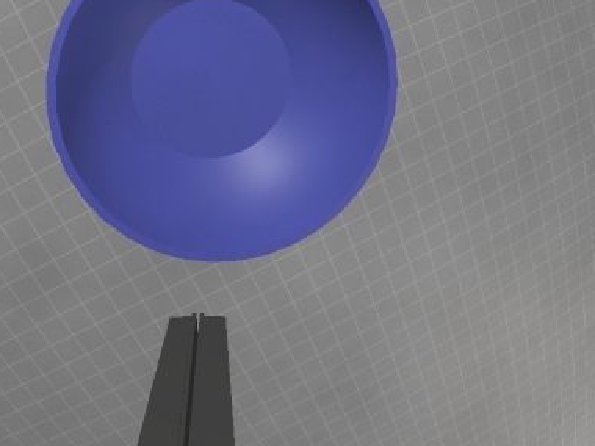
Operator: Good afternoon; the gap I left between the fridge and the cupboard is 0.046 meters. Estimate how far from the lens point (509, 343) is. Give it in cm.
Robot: 31cm
